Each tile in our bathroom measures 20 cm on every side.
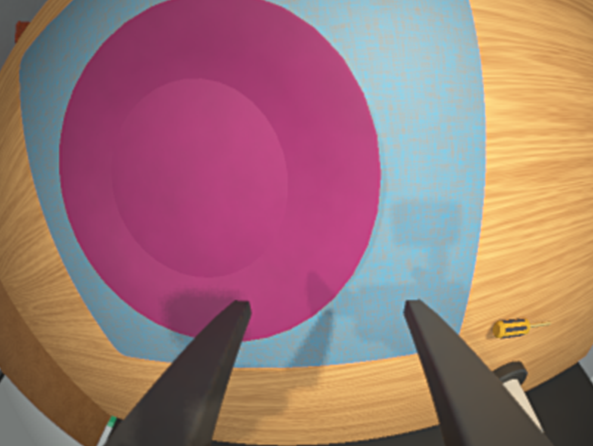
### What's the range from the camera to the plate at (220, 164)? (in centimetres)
16.7

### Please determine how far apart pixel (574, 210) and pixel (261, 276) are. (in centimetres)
30.6

